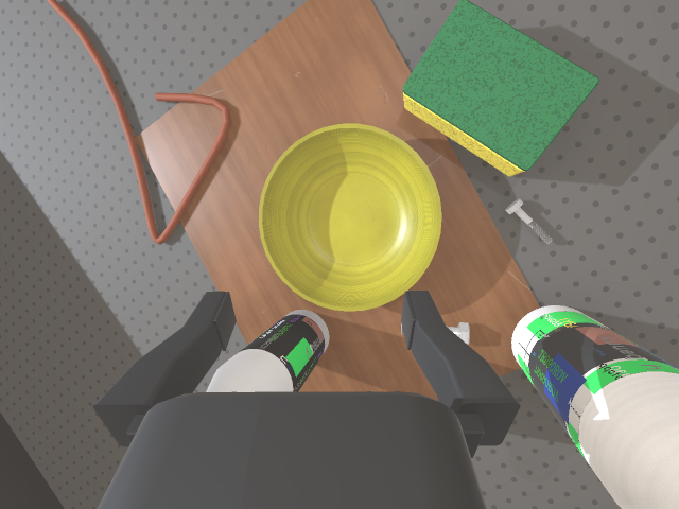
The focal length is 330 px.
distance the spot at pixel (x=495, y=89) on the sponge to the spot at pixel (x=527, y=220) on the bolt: 9.2 centimetres.
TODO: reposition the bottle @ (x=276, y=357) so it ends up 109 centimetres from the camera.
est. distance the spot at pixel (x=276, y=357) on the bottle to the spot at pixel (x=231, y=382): 3.2 centimetres.
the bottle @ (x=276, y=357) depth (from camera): 20 centimetres.
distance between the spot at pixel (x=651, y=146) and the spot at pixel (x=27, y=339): 59.7 centimetres.
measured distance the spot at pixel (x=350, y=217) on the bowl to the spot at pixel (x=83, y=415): 36.6 centimetres.
